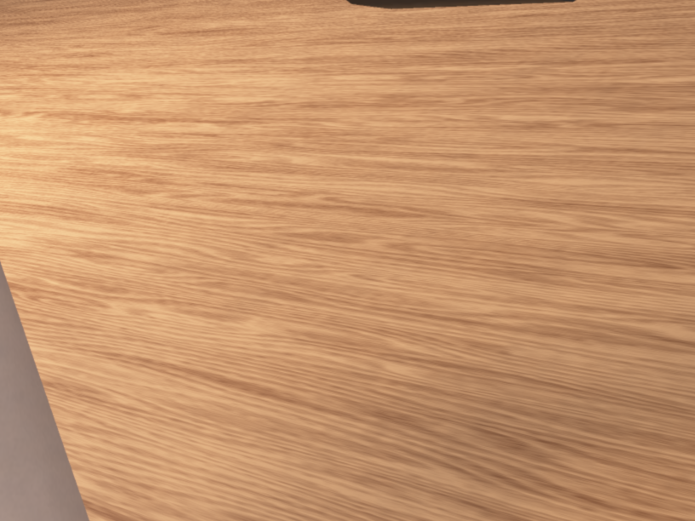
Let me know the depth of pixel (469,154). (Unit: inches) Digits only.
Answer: 44.9
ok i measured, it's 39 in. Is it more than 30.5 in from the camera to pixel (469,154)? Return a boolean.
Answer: true
